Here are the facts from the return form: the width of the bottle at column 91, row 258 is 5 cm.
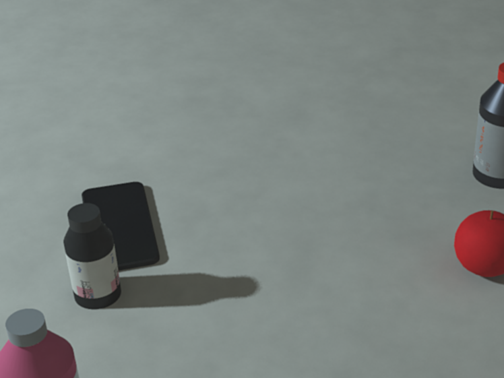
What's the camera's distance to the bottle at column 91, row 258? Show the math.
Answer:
Actual size ≈ 5.0 cm (given)
Endpoints: (66, 260), (115, 251)
Size in pixels = √((115 - 66)² + (260 - 251)²) = 50 px
Focal length ≈ 1040 px
Depth = focal length × actual size / size in pixels = 1040 × 5.0 / 50 = 104.0 cm
